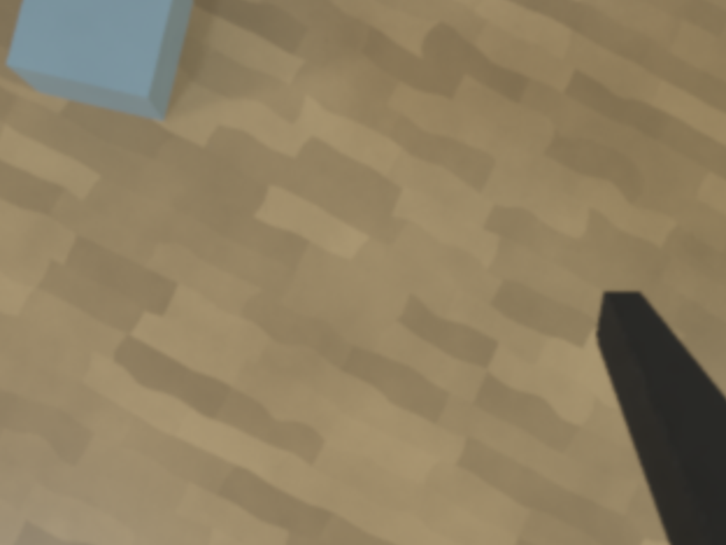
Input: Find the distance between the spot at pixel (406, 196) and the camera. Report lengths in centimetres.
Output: About 42.1 cm.
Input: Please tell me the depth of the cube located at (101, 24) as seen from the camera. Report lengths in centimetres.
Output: I'd say 36.4 cm.
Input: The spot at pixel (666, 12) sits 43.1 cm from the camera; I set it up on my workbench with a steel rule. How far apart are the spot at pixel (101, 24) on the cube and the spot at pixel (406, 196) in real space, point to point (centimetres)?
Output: 13.6 cm
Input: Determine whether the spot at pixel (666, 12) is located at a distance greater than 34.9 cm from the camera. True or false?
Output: True.
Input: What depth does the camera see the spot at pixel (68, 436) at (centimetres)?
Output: 40.9 cm from the camera.
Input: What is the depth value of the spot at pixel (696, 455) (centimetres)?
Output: 13.2 cm.
